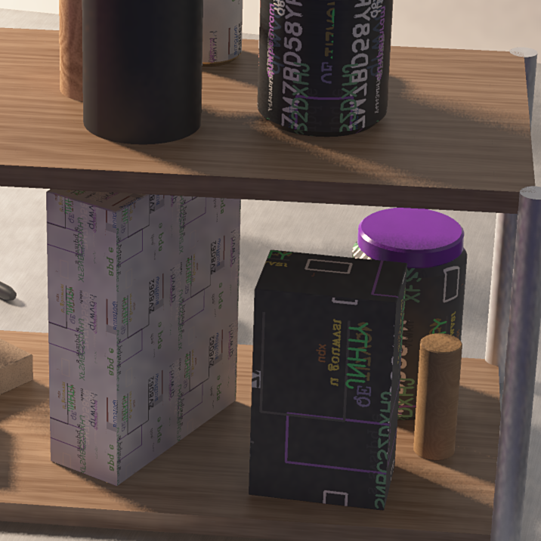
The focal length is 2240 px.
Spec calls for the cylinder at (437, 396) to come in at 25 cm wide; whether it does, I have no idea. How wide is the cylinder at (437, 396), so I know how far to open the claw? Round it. 3 cm
